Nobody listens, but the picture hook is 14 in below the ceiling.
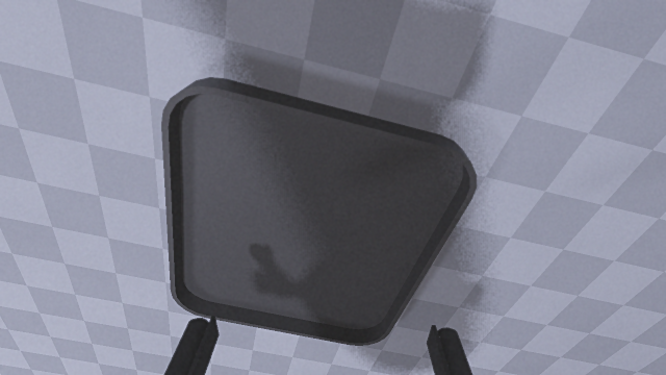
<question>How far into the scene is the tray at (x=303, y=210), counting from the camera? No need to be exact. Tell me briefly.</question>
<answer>Relative to the camera, the tray at (x=303, y=210) sits at a depth of 7 in.</answer>
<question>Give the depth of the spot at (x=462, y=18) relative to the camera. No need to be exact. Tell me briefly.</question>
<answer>The spot at (x=462, y=18) is at a depth of 5 in.</answer>
